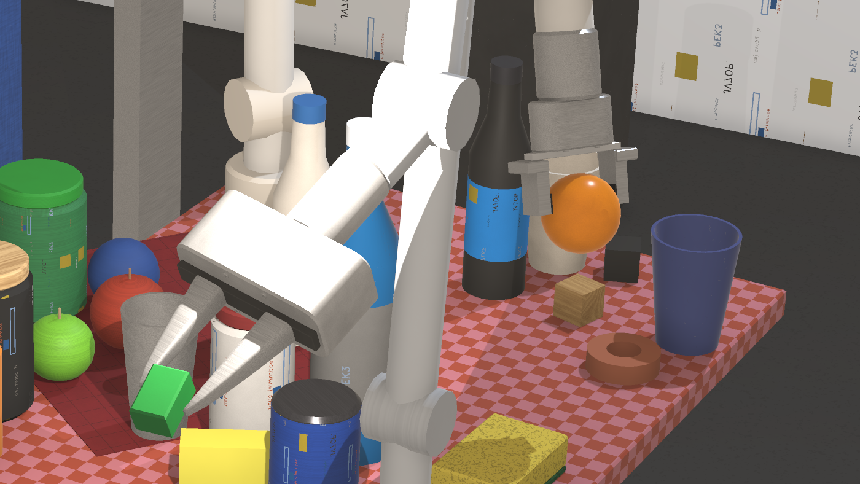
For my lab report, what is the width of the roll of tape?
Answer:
roughly 0.07 meters
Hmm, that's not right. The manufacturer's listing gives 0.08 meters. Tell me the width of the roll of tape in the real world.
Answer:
0.08 meters
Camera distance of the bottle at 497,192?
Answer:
roughly 3.62 meters
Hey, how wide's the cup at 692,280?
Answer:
roughly 0.08 meters
